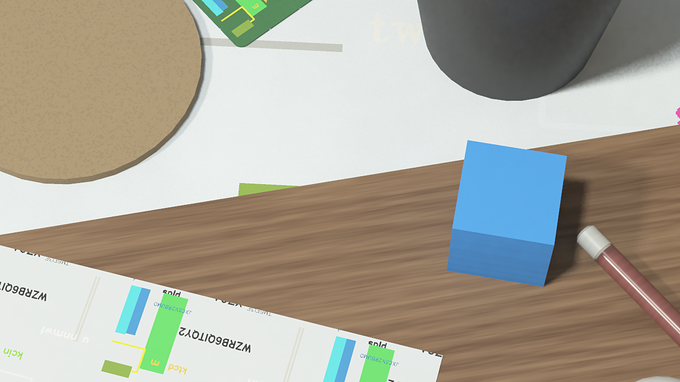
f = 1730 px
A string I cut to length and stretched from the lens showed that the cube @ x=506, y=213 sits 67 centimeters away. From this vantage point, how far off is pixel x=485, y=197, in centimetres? ~67.3 centimeters.
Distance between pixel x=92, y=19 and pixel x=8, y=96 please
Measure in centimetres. ~5.1 centimeters.
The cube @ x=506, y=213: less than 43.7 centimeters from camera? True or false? False.
